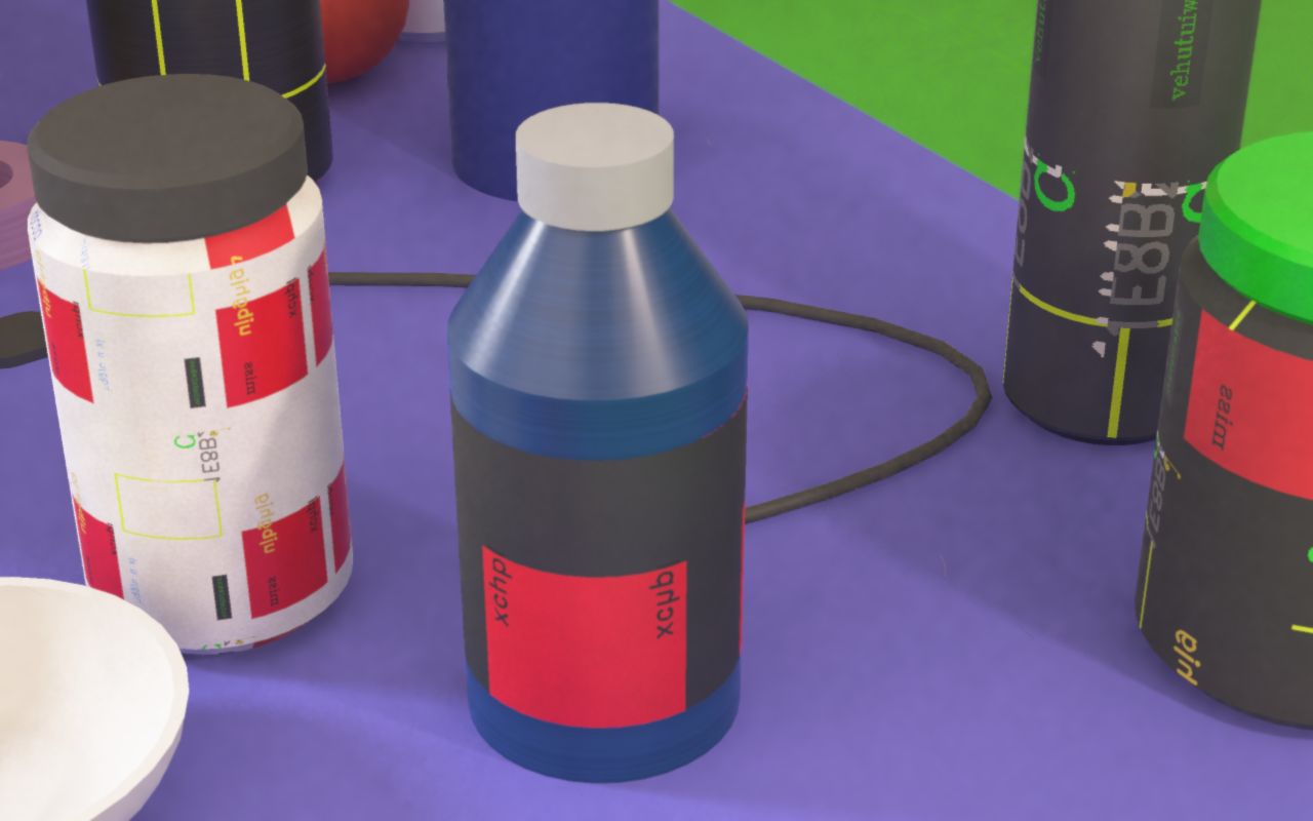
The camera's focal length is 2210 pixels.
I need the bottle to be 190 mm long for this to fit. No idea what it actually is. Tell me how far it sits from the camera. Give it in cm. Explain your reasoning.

Actual size ≈ 14.1 cm
Edge pixels: (598, 103), (598, 783)
Size in pixels = 783 - 103 = 680 px
Depth = focal length * actual size / size in pixels = 2210 * 14.1 / 680 = 45.8 cm
